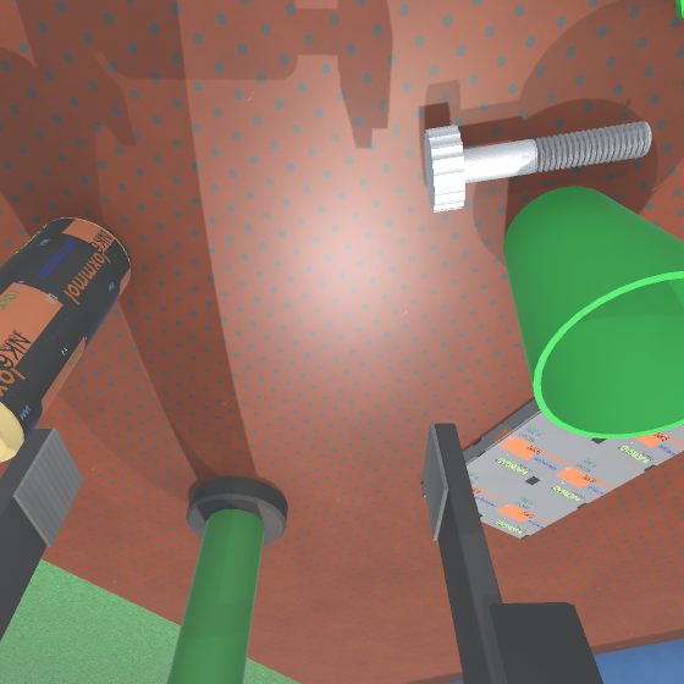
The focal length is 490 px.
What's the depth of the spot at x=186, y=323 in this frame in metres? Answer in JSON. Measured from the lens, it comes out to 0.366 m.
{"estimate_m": 0.366}
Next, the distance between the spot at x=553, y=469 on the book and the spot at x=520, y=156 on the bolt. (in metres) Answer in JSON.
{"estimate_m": 0.305}
